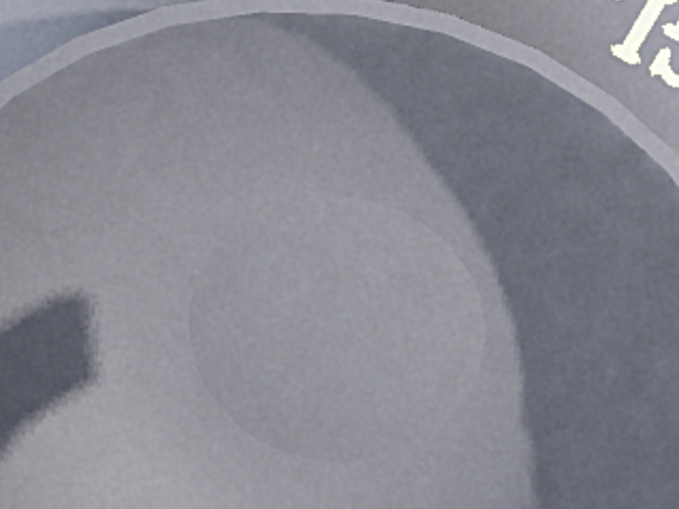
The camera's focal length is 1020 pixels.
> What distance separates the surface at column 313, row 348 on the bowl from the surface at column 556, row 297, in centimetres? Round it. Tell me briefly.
~6 cm
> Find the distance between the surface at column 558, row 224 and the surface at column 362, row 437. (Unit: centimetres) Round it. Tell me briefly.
About 7 cm apart.
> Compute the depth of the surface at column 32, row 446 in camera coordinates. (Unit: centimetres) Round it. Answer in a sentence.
Its depth is about 23 cm.
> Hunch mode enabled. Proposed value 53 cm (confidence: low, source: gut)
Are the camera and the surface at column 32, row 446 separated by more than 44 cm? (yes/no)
no
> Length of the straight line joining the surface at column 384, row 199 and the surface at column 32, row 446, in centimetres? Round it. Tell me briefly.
10 cm
